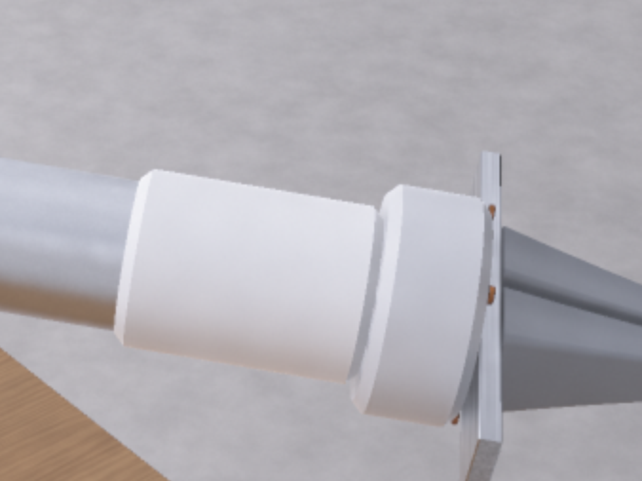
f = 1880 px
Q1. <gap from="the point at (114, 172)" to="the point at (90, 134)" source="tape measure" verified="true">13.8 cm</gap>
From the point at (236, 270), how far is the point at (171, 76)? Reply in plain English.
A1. The Euclidean distance from the point at (236, 270) to the point at (171, 76) measures 289.4 cm.

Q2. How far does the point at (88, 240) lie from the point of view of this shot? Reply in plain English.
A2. Measured from the camera, the point at (88, 240) is 59.5 cm away.

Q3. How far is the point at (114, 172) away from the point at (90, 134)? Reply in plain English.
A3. The vector from the point at (114, 172) to the point at (90, 134) has a length of 13.8 cm.

